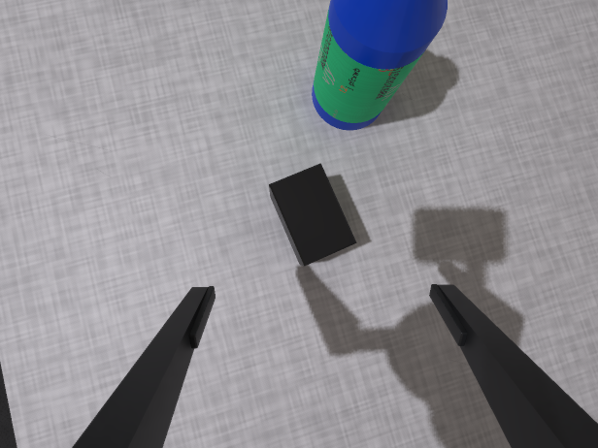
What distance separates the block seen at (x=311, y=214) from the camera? I'd estimate 21.4 centimetres.
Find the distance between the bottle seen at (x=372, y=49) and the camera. It's roughly 16.8 centimetres from the lens.
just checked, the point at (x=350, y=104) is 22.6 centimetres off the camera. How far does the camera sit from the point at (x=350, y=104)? It's 22.6 centimetres away.
